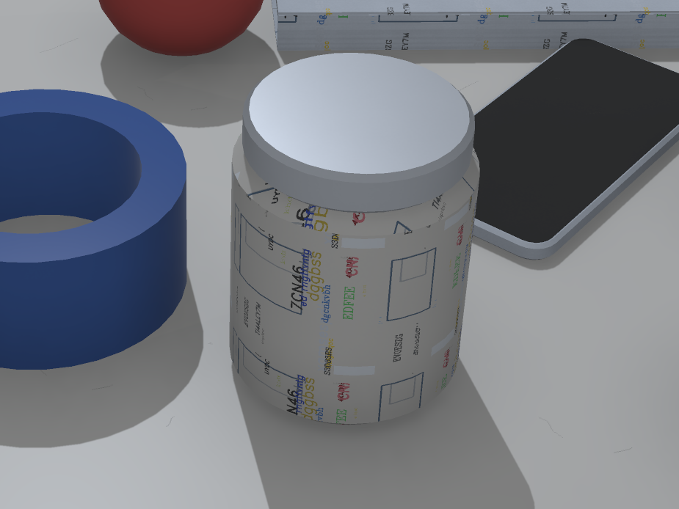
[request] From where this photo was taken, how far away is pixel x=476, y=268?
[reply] 690mm.
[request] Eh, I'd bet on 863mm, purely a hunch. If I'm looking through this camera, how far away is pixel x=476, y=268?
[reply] 690mm.
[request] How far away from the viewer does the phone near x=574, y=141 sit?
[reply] 748mm.
